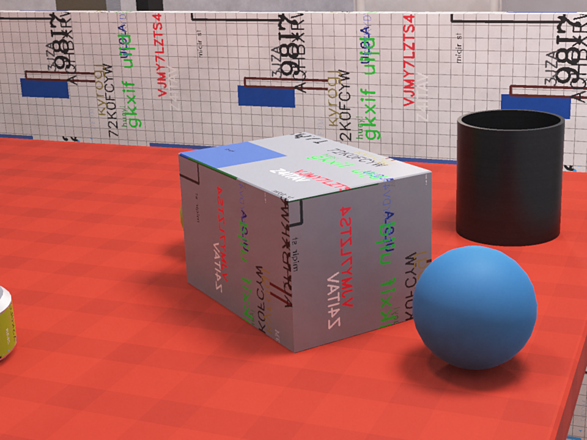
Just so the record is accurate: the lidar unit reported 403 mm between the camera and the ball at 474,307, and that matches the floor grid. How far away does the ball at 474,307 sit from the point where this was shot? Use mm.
403 mm.
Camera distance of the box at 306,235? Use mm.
440 mm.
